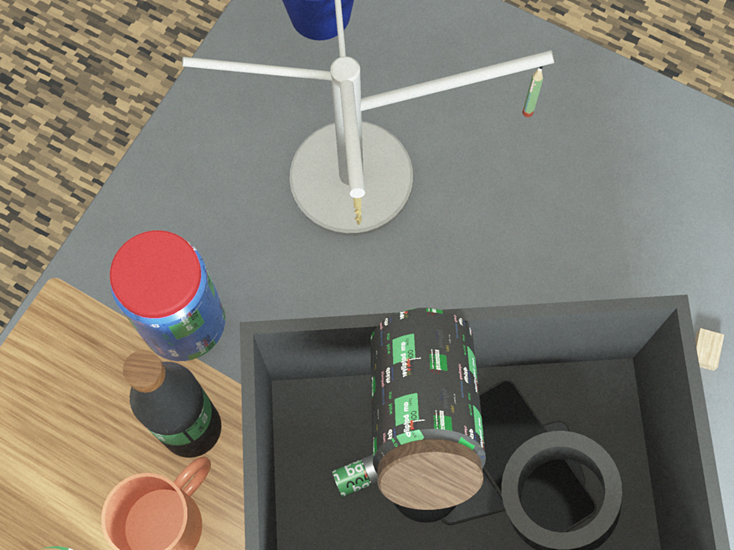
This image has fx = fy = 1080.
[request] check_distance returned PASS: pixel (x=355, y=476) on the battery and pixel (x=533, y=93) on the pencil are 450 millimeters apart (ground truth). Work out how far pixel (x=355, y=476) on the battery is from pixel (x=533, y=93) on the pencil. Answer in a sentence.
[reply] The distance from pixel (x=355, y=476) on the battery to pixel (x=533, y=93) on the pencil is 450 millimeters.
